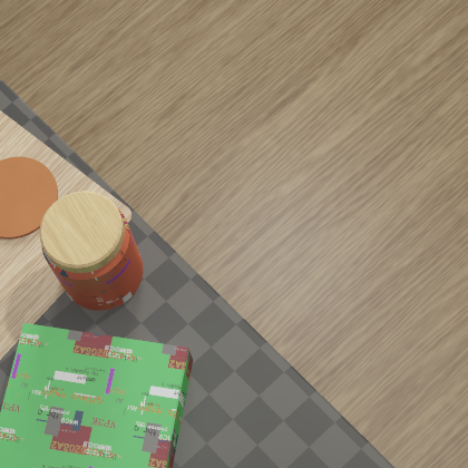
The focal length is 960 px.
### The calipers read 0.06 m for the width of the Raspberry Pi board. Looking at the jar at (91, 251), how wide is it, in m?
0.071 m

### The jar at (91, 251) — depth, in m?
0.772 m

